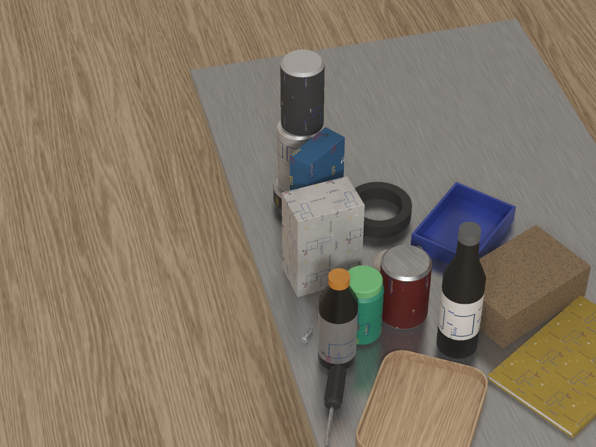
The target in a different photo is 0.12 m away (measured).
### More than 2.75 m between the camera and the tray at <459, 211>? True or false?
False.

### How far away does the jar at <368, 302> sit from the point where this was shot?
2.04 m.

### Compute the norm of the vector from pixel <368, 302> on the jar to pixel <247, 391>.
0.94 m.

